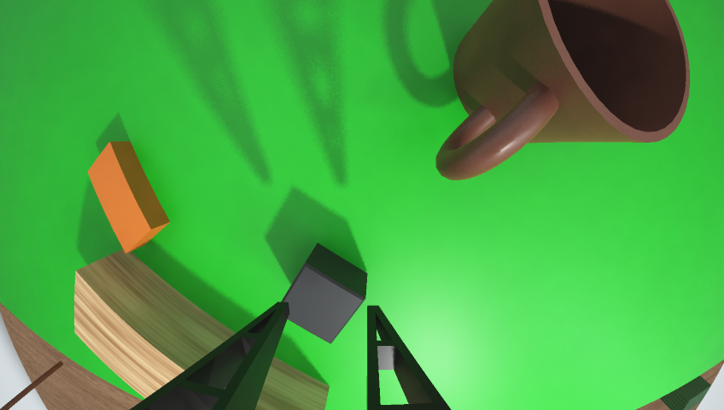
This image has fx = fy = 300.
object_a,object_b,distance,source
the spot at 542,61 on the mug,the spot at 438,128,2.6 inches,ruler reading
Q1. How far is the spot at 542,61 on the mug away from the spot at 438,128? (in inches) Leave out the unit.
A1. 2.6

